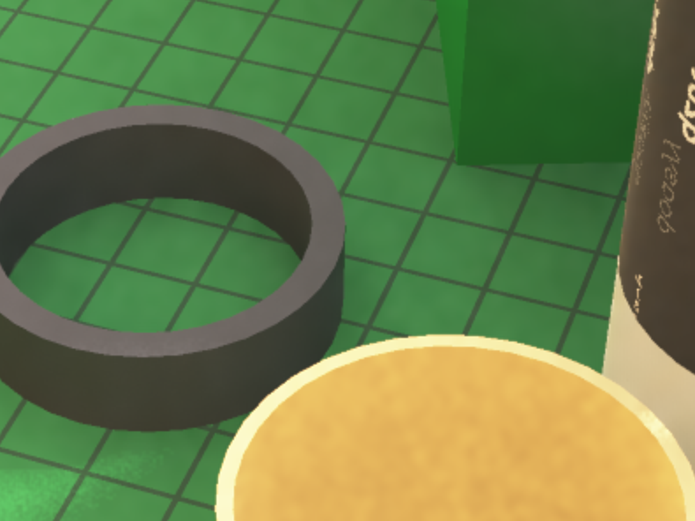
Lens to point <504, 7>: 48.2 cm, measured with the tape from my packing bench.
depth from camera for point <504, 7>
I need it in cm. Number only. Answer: 48.2
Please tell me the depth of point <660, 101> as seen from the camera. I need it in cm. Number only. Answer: 39.1
